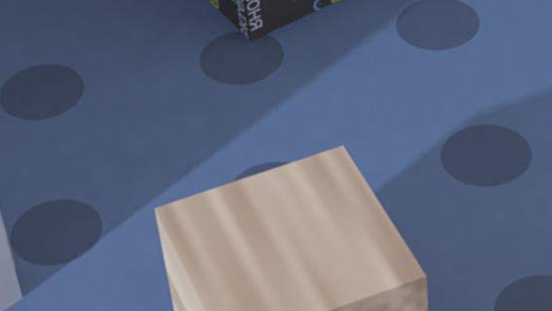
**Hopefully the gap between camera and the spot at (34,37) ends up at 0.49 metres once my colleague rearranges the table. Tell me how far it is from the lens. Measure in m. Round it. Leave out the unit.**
0.37

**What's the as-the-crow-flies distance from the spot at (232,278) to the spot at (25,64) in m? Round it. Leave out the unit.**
0.11

